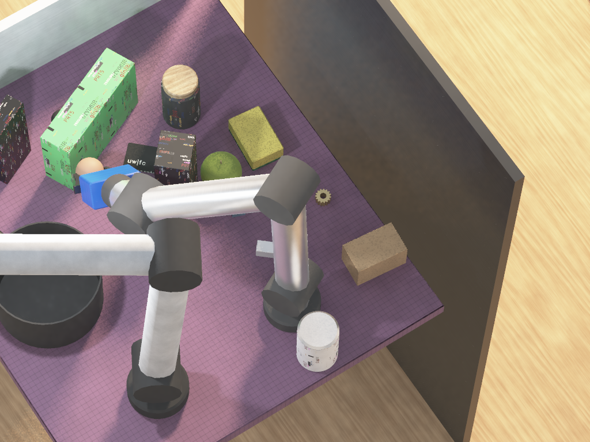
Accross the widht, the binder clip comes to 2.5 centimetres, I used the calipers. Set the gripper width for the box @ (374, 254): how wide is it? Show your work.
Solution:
Depth ≈ 481.9 cm
Edge pixels: (346, 267), (402, 240)
Span in the image = √((402 − 346)² + (267 − 240)²) = 62 px
Focal length ≈ 2680 px
Actual span = depth × span in the image ÷ focal length = 481.9 × 62 ÷ 2680 = 11.1 cm
